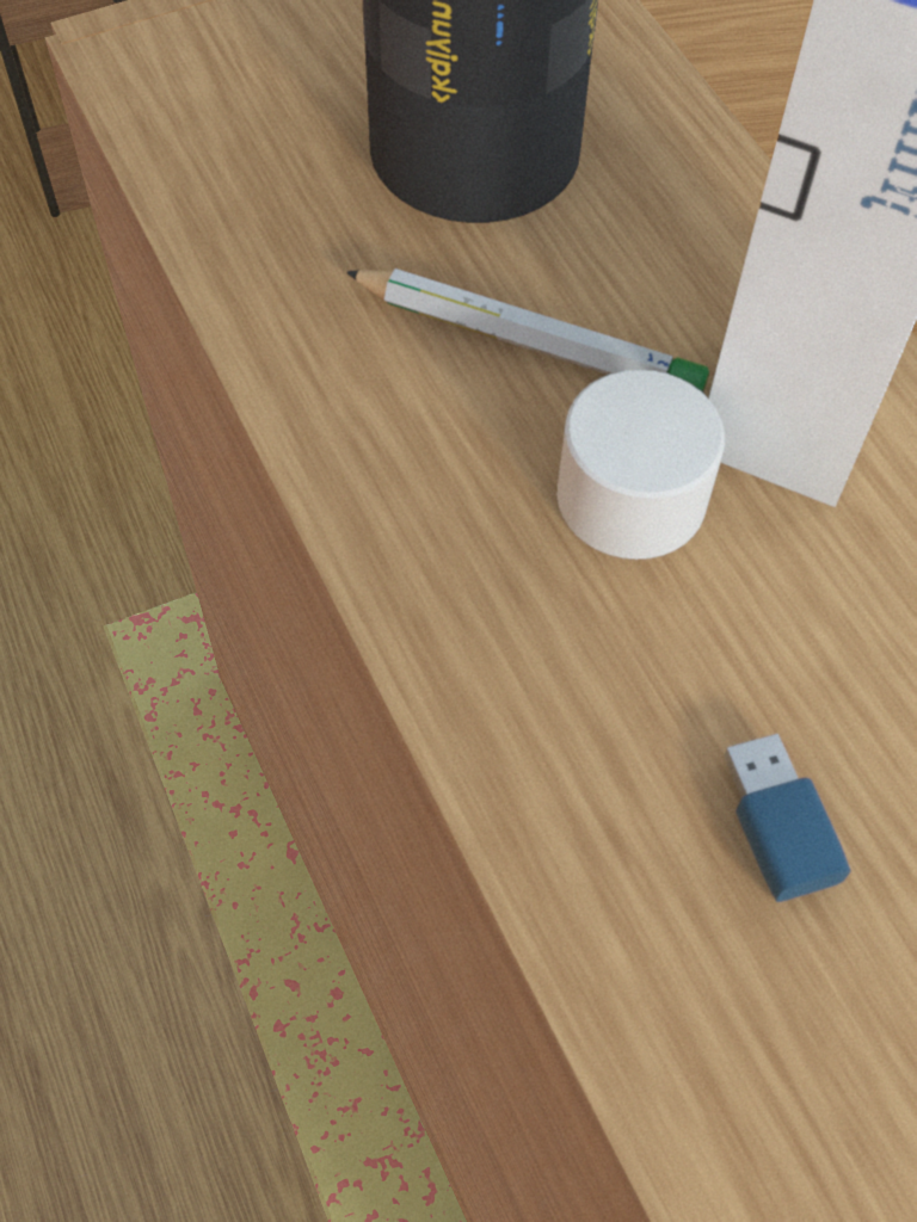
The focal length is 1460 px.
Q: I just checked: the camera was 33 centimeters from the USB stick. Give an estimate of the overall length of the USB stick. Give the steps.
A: Depth = 33.0 cm, as given
Opposite edges: (751, 741), (814, 890)
Size in the image = sqrt((814 - 751)**2 + (890 - 741)**2) = 162 px
Physical size = depth * size in the image / focal length = 33.0 * 162 / 1460 = 3.7 cm
